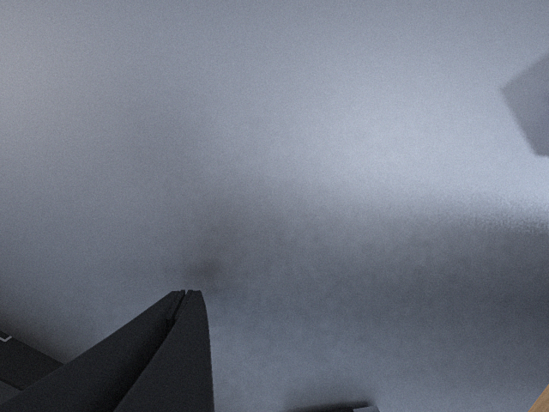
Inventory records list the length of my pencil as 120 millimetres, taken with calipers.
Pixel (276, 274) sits 129 millimetres from the camera.
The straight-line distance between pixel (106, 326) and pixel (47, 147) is 79 millimetres.
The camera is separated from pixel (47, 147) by 115 millimetres.
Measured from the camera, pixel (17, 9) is 107 millimetres away.
